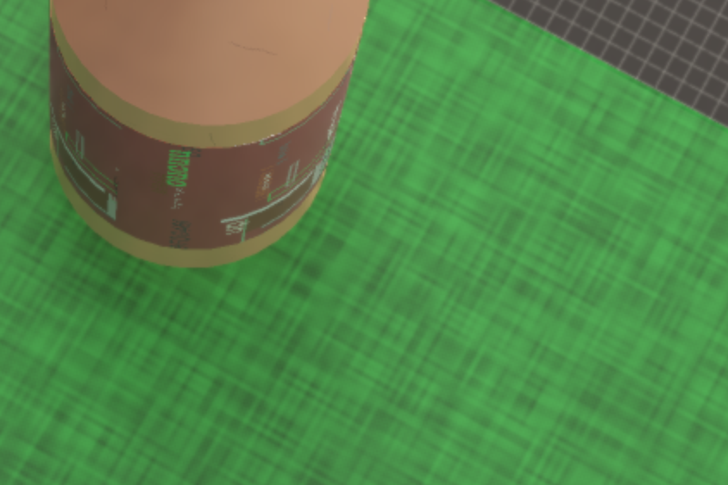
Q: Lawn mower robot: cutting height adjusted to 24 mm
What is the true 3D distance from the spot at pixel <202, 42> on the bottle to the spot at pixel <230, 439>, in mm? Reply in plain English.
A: I'd say 132 mm.
